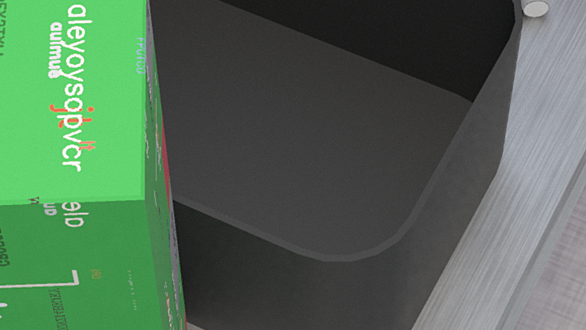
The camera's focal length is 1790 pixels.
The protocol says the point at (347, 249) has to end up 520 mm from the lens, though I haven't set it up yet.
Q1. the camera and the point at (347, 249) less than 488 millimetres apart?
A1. No

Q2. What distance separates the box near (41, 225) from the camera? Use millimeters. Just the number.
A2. 412

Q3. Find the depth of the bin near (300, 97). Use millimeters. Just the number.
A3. 666

